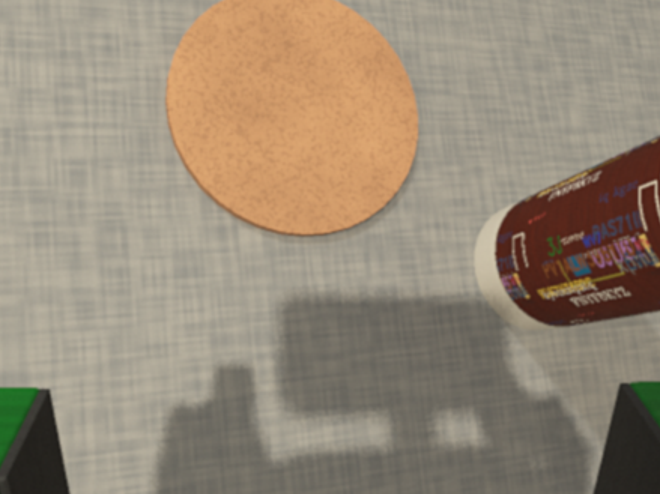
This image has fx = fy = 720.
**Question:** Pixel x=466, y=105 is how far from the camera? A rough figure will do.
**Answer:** 30 cm

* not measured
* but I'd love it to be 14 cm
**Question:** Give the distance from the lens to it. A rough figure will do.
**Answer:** 30 cm

